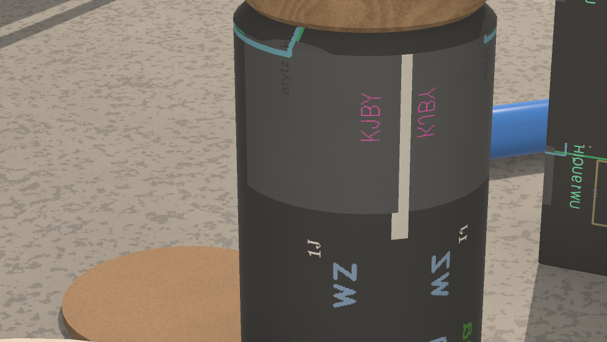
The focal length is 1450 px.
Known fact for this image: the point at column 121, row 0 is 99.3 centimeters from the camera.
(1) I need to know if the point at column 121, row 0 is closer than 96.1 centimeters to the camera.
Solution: No
